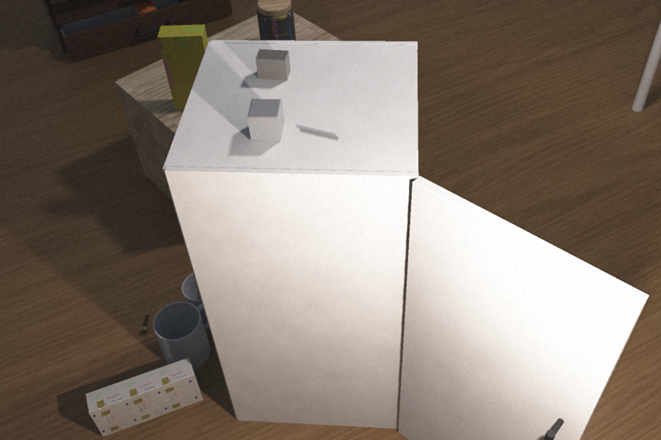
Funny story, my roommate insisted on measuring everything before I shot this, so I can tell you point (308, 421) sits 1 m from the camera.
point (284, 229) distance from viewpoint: 0.707 m
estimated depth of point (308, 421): 1 m
